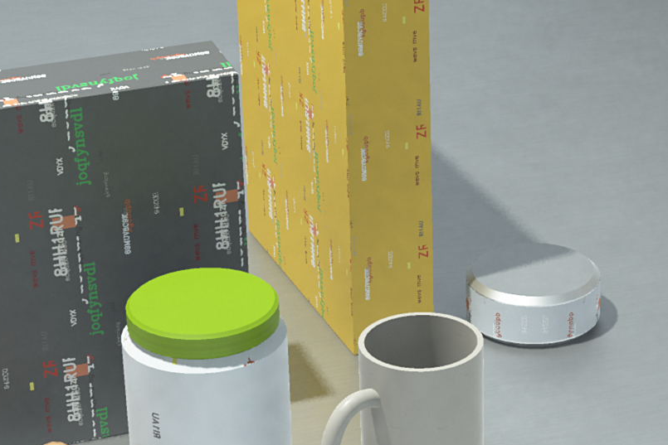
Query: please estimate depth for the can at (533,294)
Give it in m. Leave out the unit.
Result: 1.43
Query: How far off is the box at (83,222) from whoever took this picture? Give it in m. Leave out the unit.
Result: 1.3
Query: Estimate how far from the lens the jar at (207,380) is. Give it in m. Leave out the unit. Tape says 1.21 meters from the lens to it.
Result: 1.21
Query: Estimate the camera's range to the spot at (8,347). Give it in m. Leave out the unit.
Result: 1.32
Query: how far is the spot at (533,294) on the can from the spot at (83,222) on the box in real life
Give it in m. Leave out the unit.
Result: 0.3
